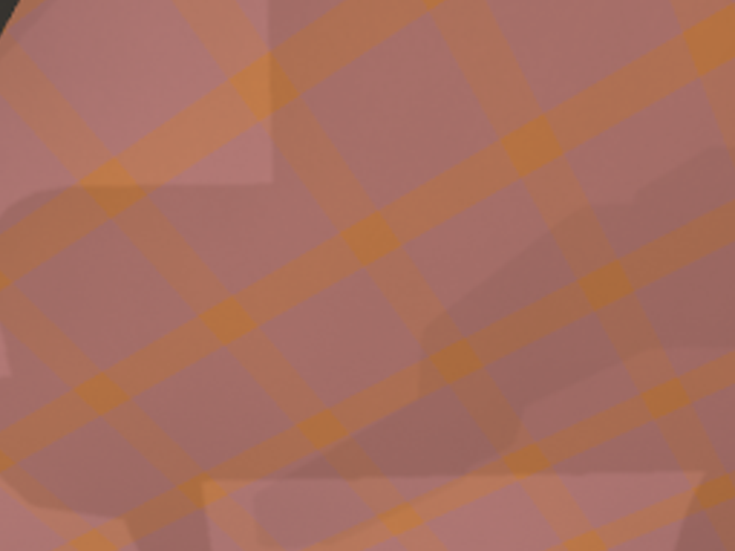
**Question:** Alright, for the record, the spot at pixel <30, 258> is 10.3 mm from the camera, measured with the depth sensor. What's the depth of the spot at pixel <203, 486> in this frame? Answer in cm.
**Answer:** Approximately 12.3cm.

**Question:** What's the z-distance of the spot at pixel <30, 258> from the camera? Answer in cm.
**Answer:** It looks closer to 10.3cm, so I'd double-check that 10.3 mm.

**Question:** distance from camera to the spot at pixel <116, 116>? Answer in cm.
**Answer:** Approximately 9.4cm.

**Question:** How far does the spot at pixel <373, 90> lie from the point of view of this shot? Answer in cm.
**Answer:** Approximately 9.3cm.

